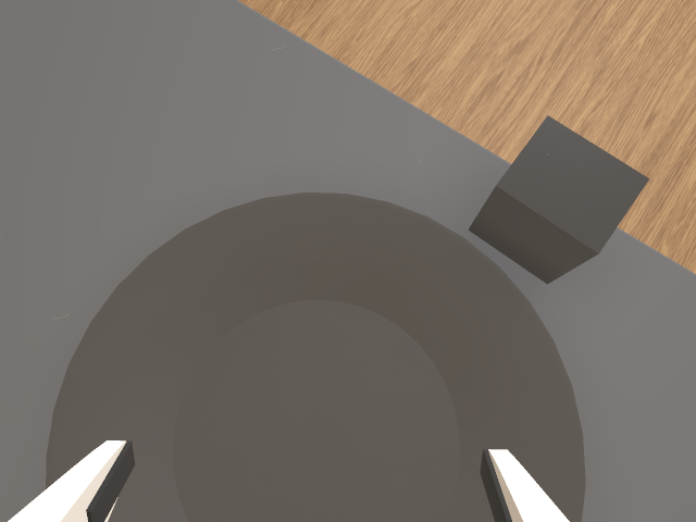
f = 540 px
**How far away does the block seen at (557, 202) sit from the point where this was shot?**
Approx. 20.4 cm.

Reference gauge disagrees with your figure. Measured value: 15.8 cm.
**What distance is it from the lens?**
15.8 cm.

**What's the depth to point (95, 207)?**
Approx. 21.1 cm.

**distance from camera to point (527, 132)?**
Approx. 94.1 cm.

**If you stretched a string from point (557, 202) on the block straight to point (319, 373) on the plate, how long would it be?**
Approx. 9.7 cm.

